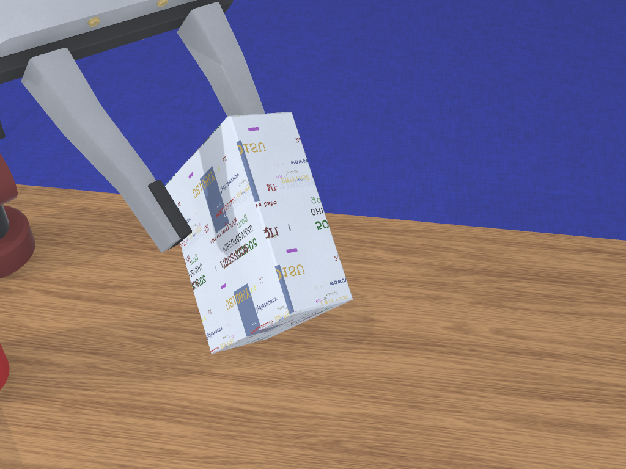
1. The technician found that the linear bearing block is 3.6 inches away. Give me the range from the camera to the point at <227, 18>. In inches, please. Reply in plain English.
The depth is 107.9 inches.
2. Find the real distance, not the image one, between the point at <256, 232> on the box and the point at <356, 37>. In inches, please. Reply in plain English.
My estimate is 97.3 inches.
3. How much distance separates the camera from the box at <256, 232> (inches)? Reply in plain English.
11 inches, roughly.
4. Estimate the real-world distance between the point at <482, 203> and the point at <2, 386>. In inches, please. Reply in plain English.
Straight line: 60.2 inches.
